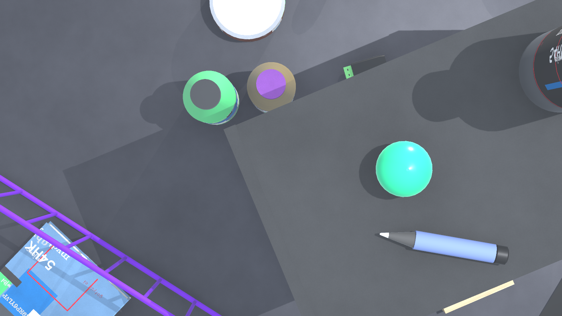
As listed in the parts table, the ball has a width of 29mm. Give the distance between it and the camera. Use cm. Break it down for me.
Real size ≈ 2.9 cm, as given
Opposite edges: (375, 169), (432, 169)
Size in the image = 432 − 375 = 57 px
Focal length ≈ 970 px
Distance = focal length × real size ÷ size in the image = 970 × 2.9 ÷ 57 = 49.4 cm
